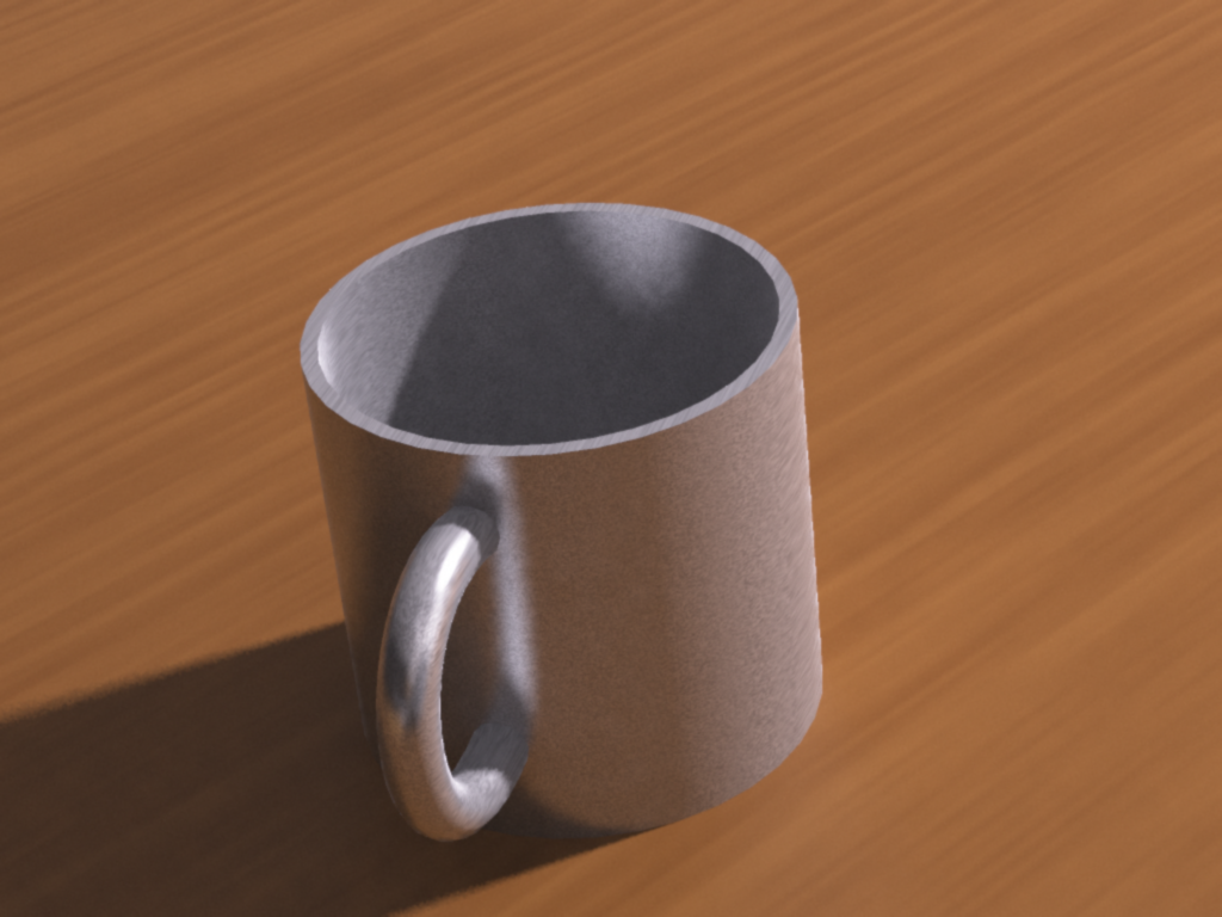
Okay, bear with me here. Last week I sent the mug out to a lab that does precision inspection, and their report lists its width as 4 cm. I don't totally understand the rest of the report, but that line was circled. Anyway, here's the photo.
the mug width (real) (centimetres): 4
